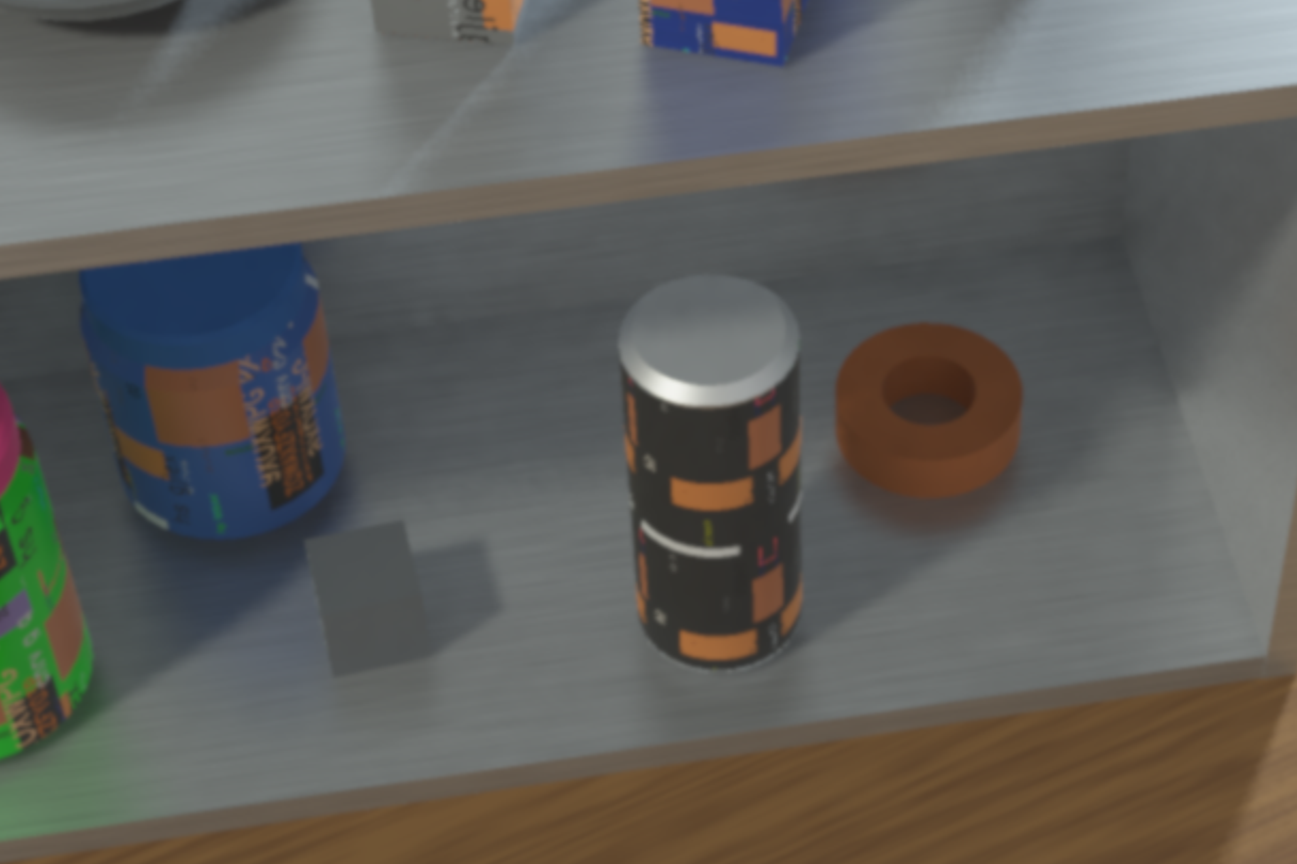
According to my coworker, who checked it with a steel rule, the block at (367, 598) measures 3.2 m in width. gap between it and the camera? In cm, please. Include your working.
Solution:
3.2 m can't be right, so I'll go by the picture.
Real size ~ 3.2 cm
Opposite edges: (318, 608), (418, 588)
Size in pixels = sqrt((418 - 318)**2 + (608 - 588)**2) = 102 px
Focal length ~ 3120 px
Depth = focal length * real size / size in pixels = 3120 * 3.2 / 102 = 97.9 cm
